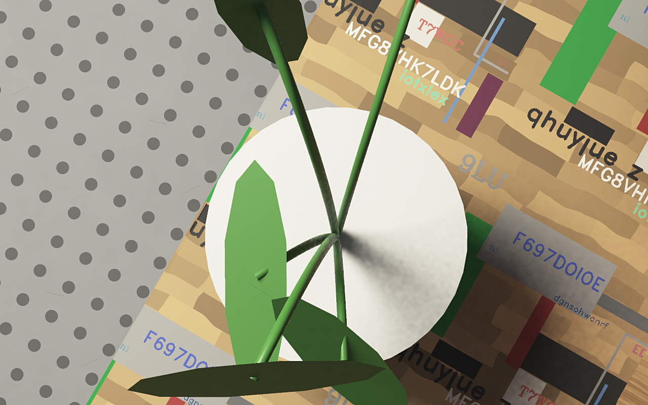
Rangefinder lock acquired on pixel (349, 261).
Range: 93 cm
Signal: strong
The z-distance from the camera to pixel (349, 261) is 93 cm.
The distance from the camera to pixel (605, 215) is 108.9 cm.
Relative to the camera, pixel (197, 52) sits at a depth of 191.9 cm.
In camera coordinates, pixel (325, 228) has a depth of 93.2 cm.
